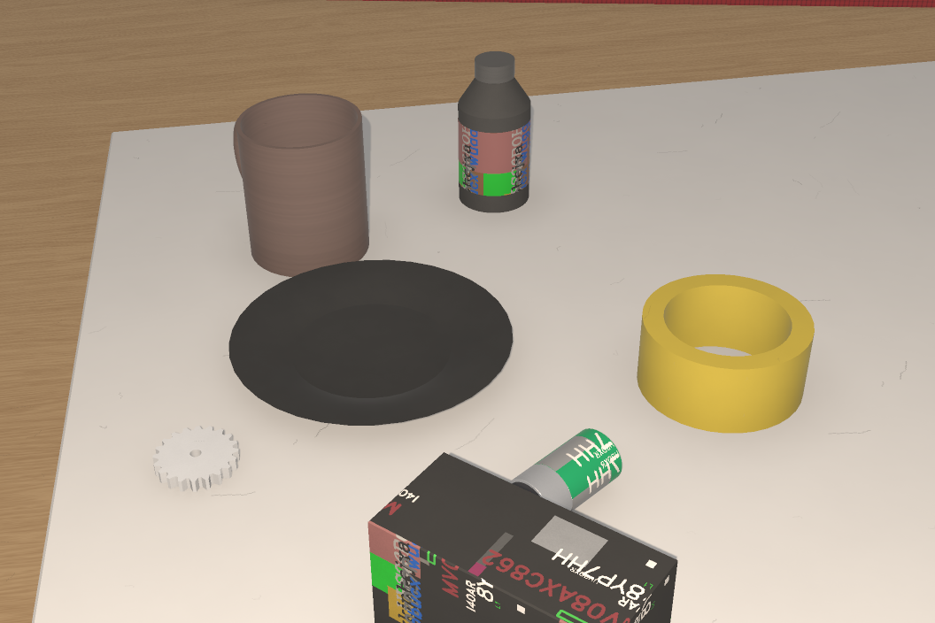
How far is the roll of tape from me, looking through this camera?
74.7 centimeters.
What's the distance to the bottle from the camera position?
96 centimeters.
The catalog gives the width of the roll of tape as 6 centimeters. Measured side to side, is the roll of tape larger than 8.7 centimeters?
Nope.
